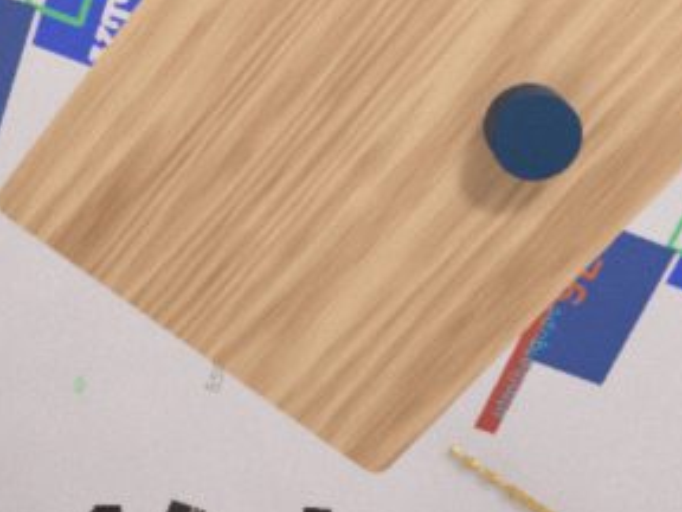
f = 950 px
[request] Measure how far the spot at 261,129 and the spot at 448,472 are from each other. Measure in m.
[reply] 0.2 m.
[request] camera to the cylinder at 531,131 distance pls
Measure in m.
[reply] 0.401 m.
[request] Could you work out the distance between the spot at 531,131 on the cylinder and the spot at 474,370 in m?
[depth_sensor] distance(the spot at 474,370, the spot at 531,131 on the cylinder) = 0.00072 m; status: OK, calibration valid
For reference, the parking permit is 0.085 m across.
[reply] That 0.00072 m doesn't fit this picture. I'd estimate 0.128 m.
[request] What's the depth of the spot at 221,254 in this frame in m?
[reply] 0.442 m.
